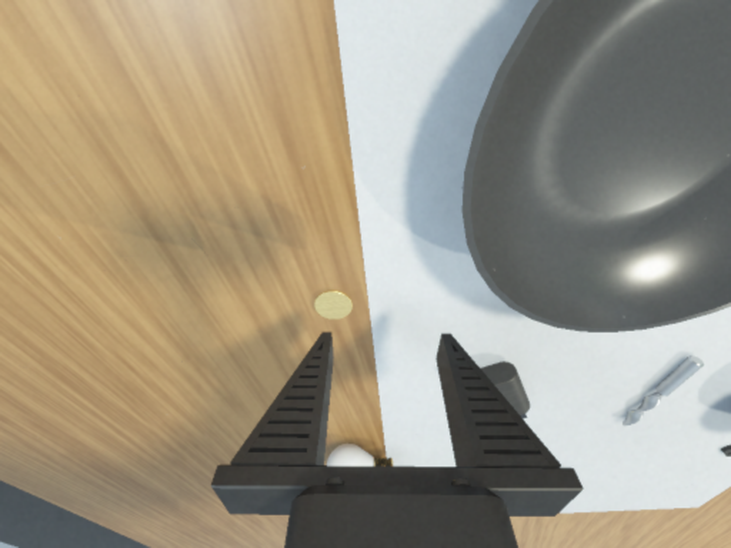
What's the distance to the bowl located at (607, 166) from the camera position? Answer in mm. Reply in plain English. Seen from the camera, the bowl located at (607, 166) lies at a depth of 137 mm.
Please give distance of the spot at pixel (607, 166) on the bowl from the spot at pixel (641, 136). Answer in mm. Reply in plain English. As the crow flies, the spot at pixel (607, 166) on the bowl to the spot at pixel (641, 136) is 14 mm.
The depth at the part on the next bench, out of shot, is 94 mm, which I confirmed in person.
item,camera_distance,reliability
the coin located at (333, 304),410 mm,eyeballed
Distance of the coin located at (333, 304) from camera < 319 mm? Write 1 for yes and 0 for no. 1
